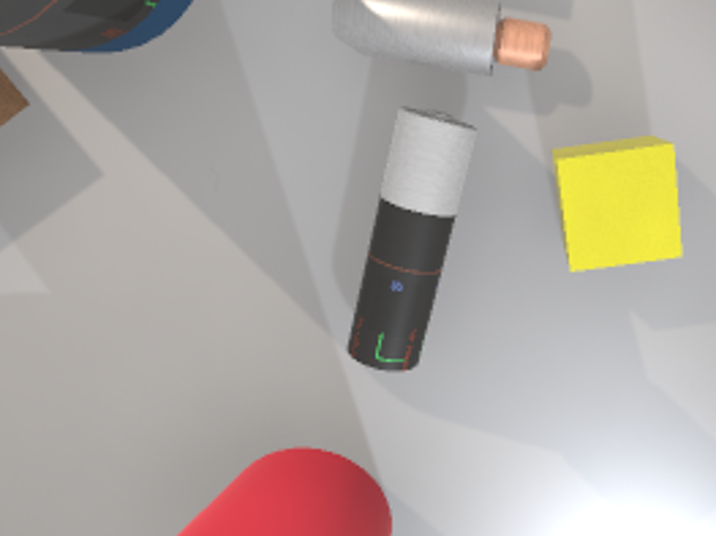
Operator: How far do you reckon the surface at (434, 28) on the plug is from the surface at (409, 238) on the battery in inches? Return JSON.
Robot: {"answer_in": 2.1}
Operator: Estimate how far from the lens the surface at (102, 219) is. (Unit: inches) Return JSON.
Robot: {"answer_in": 8.7}
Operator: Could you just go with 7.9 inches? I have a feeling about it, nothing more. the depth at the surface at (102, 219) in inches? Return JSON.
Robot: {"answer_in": 8.7}
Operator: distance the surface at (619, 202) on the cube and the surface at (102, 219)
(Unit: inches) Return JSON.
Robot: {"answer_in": 5.8}
